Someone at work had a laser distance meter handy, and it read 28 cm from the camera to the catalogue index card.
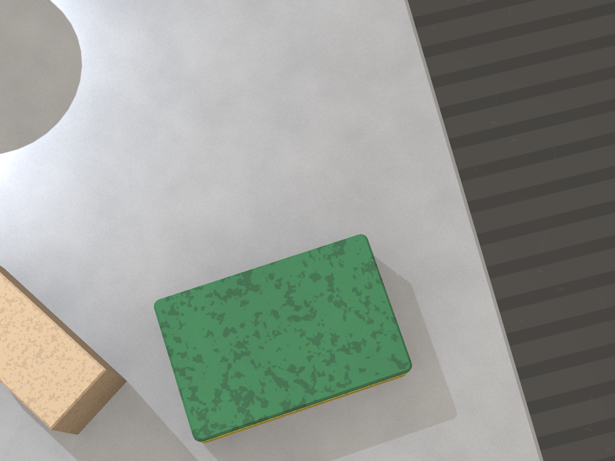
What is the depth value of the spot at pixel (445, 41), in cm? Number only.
141.2
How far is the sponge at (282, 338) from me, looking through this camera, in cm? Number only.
45.3
